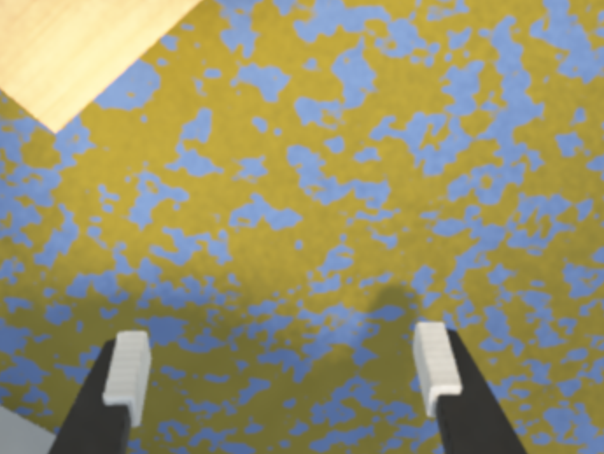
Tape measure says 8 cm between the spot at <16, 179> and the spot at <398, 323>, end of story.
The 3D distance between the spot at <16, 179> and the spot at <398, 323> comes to 8 cm.
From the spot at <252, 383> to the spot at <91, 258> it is 5 cm.
